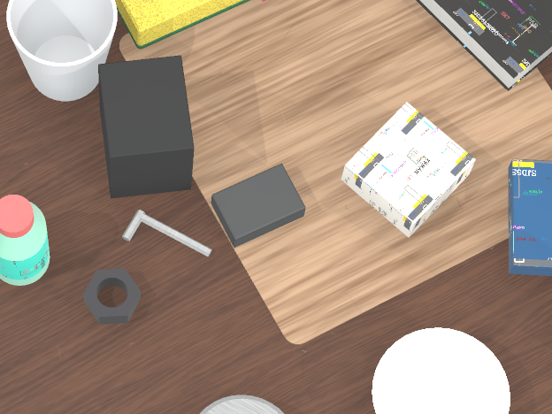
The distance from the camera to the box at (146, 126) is 157 cm.
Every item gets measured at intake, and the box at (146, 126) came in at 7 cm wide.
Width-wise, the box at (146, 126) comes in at 7 cm.
